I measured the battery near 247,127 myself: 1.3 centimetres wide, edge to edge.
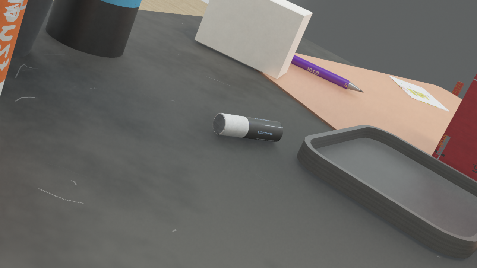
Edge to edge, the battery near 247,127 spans 1.3 centimetres.
